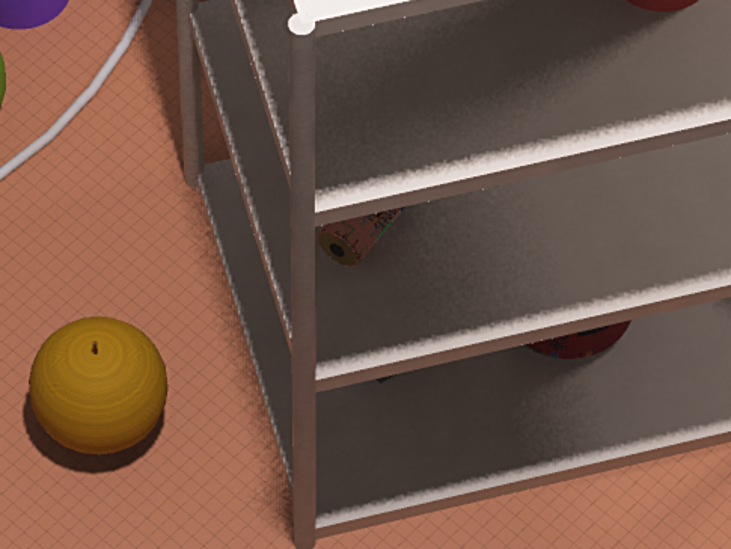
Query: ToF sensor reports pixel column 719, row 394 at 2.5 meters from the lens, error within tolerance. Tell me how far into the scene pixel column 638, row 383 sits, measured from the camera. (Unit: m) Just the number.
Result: 2.5
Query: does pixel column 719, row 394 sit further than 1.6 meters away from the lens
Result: yep
